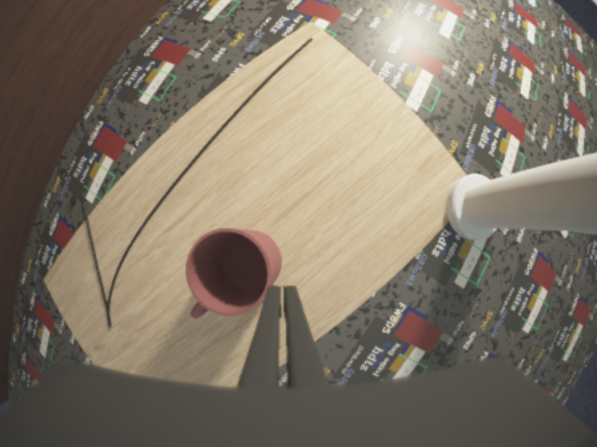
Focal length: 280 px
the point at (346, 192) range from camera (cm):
34.4
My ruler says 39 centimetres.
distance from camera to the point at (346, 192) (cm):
39
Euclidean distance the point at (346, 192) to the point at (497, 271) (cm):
29.6
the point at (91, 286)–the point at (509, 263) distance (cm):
74.3
